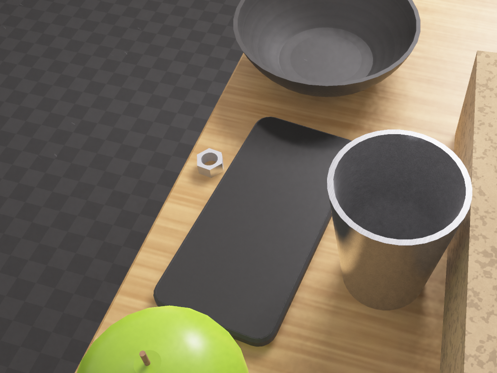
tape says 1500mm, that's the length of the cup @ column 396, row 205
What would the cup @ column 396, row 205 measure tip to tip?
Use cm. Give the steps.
1500mm can't be right, so I'll go by the picture.
Distance ≈ 34.5 cm
Endpoints: (344, 282), (429, 137)
Apparent size = sqrt((429 - 344)^2 + (282 - 137)^2) = 168 px
Focal length ≈ 650 px
Actual size = distance * apparent size / focal length = 34.5 * 168 / 650 = 8.9 cm
